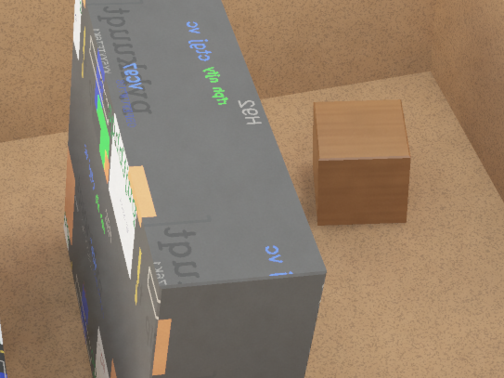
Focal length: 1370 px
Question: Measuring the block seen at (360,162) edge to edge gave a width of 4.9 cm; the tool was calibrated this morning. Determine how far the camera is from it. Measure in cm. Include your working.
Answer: Actual size ≈ 4.9 cm (given)
Endpoints: (312, 163), (409, 161)
Apparent size = √((409 - 312)² + (163 - 161)²) = 97 px
Depth = focal length × actual size / apparent size = 1370 × 4.9 / 97 = 69.2 cm
